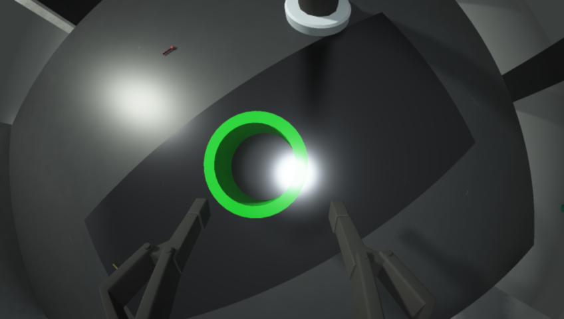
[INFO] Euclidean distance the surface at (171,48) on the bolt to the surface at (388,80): 31cm.
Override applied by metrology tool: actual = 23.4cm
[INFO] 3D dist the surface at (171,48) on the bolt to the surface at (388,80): 23.4cm.
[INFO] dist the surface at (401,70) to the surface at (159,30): 29cm.
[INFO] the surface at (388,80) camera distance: 17.1cm.
